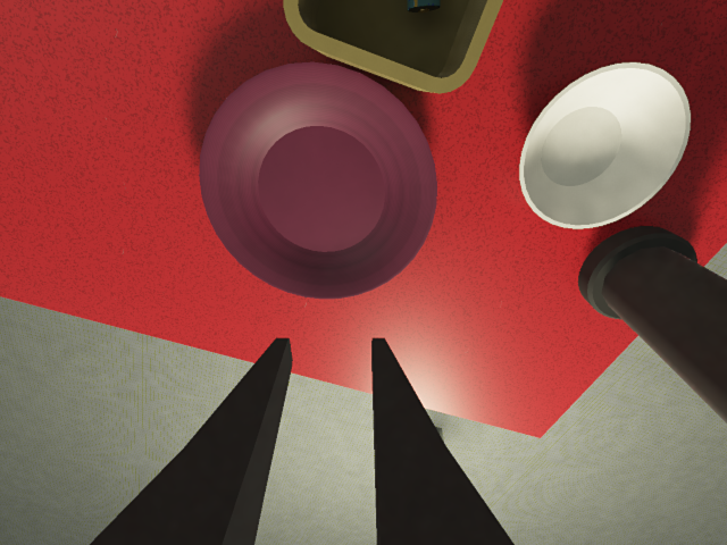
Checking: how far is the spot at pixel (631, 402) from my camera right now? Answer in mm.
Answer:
1492
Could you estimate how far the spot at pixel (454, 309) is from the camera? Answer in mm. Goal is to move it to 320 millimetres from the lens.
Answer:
348
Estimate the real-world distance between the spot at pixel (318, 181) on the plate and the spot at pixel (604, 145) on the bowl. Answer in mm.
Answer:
229
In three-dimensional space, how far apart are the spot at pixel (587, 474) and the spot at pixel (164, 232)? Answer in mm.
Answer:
2265
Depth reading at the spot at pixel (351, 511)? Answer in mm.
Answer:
2033
